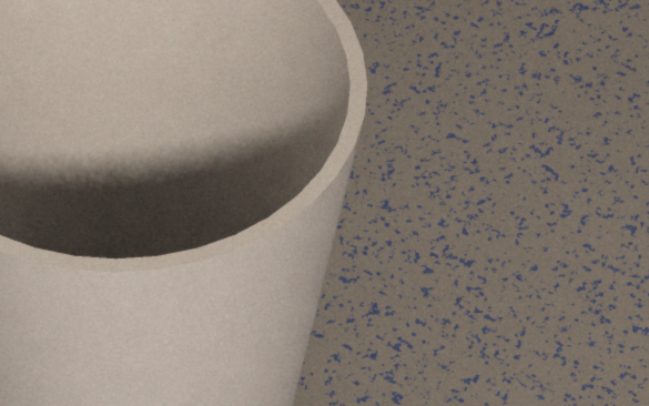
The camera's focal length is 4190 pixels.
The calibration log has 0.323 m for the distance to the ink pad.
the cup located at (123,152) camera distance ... 0.795 m
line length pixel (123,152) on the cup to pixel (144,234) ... 0.021 m
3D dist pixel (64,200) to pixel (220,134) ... 0.035 m
